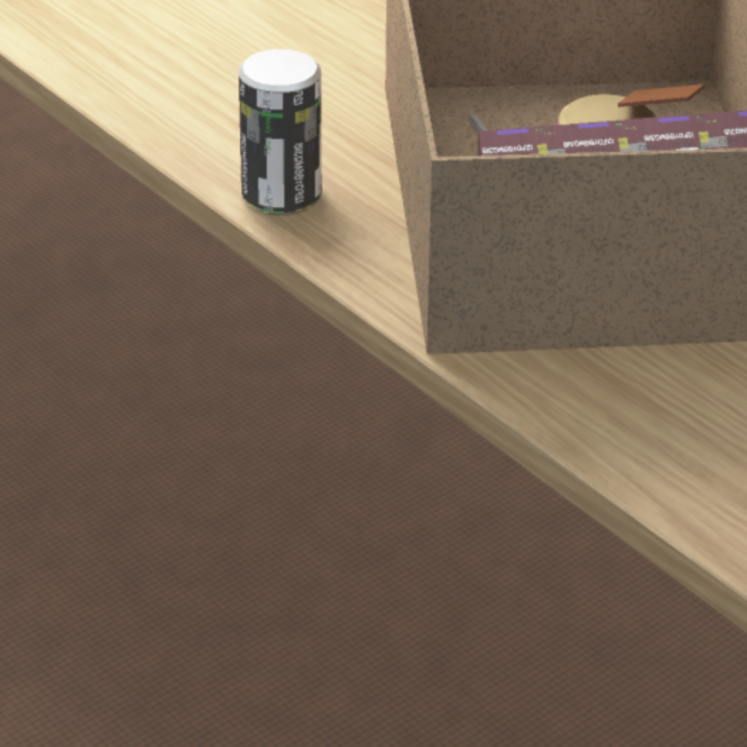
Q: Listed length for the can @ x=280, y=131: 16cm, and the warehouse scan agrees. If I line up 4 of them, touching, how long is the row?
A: 64cm
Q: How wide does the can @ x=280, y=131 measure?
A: About 8cm
